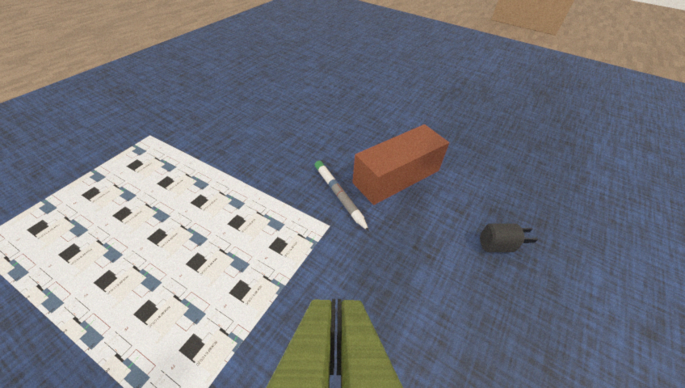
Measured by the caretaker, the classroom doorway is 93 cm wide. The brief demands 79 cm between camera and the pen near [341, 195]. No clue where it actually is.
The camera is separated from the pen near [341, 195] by 35.8 cm.
